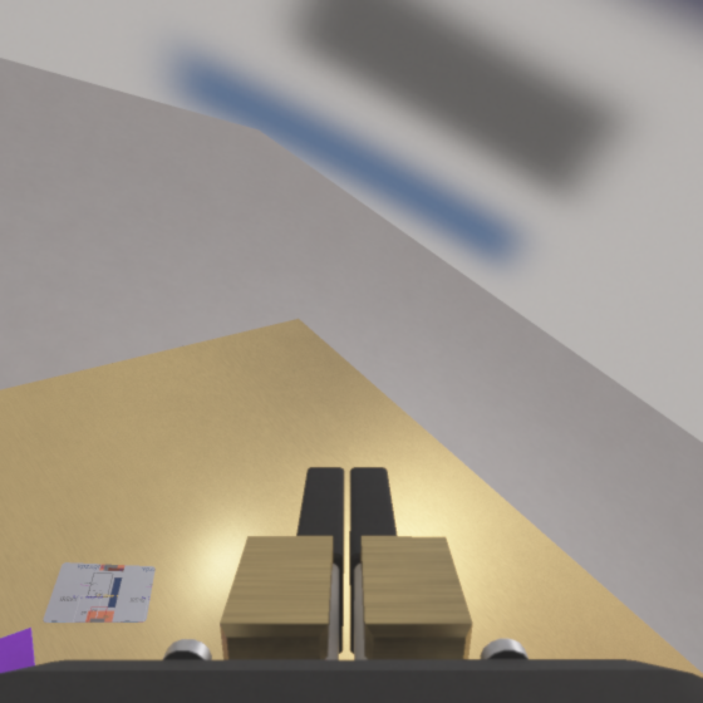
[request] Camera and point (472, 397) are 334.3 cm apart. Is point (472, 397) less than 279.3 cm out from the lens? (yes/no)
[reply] No
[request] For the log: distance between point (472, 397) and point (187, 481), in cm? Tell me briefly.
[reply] Straight line: 288 cm.
